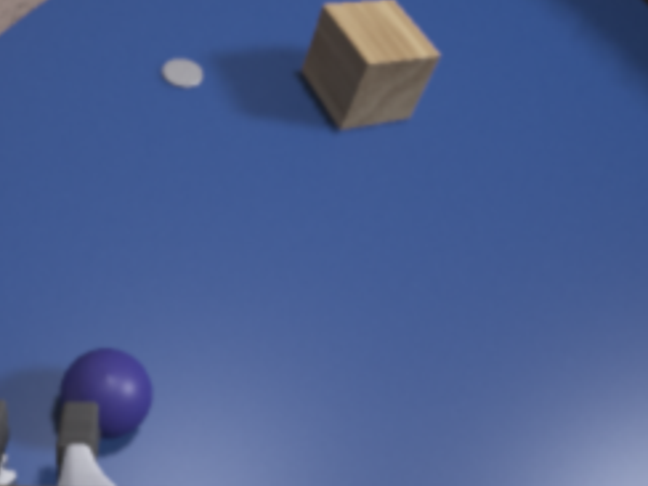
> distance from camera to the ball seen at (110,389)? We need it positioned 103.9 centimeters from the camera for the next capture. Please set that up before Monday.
about 18.5 centimeters
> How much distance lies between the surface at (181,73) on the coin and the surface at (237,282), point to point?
about 11.3 centimeters
